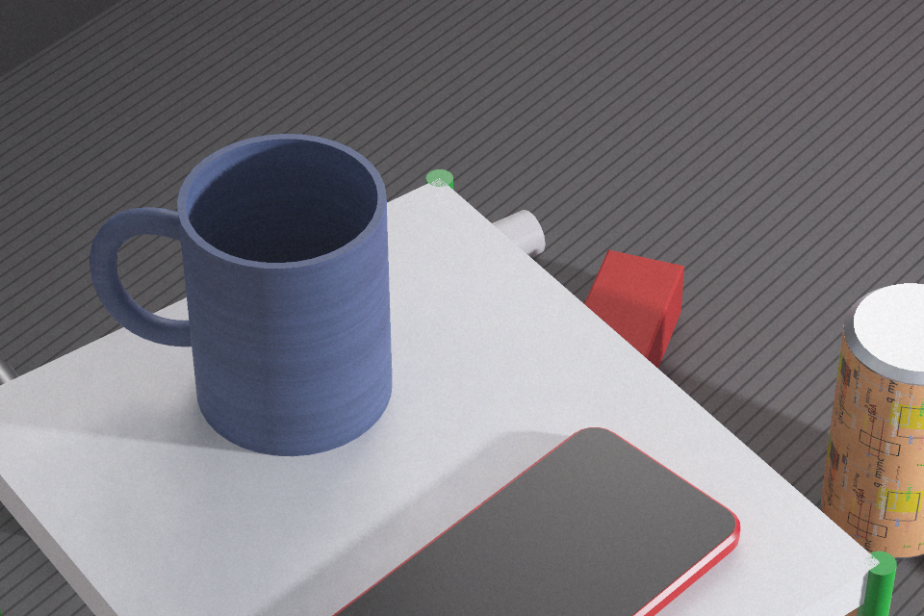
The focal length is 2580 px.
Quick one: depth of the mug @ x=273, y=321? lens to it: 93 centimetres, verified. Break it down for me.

Depth = 93.0 cm (your figure)
There's nothing to calculate: the depth is 93.0 cm.
